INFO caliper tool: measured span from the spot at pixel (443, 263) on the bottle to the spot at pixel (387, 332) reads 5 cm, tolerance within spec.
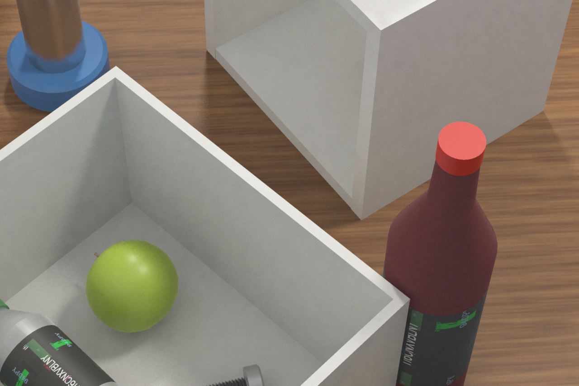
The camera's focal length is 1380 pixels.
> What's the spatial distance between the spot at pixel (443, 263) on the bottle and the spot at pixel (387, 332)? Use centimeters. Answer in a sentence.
It comes to 5 centimeters.
